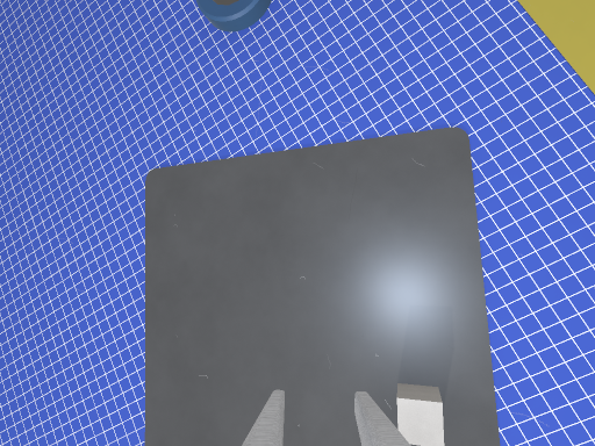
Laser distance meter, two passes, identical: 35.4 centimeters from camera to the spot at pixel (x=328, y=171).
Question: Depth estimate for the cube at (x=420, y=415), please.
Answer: ~27.8 centimeters.

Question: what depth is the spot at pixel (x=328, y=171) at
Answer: 35.4 centimeters.

